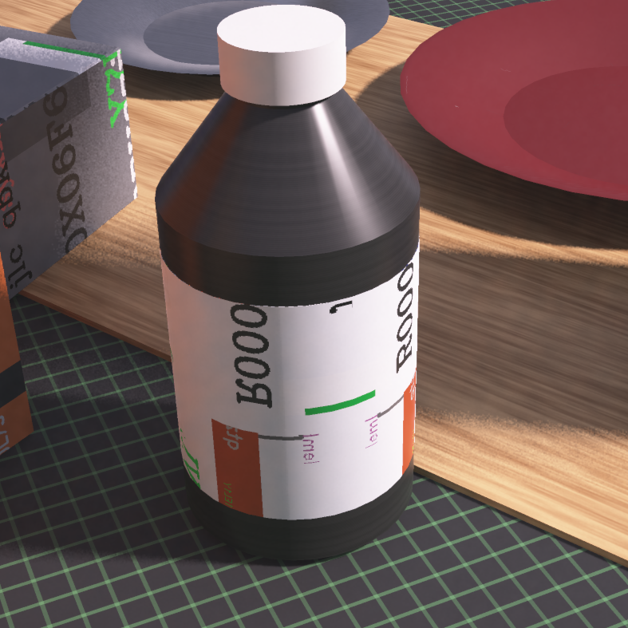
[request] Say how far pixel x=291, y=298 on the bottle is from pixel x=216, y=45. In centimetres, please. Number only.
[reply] 37.1
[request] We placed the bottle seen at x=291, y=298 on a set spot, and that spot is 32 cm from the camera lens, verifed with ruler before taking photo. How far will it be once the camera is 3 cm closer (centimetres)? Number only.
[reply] 29
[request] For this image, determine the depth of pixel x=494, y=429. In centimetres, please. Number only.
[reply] 41.7
